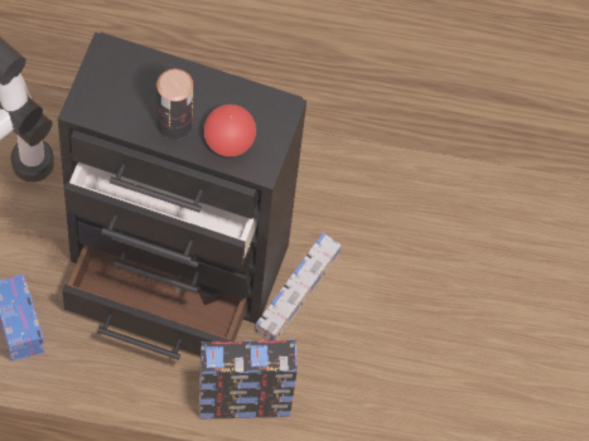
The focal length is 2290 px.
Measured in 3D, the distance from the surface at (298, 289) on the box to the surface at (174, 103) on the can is 0.65 meters.
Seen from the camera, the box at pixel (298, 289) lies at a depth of 3.92 meters.
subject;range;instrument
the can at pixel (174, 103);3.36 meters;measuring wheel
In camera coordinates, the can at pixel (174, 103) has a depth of 3.36 meters.
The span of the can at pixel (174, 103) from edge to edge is 0.05 meters.
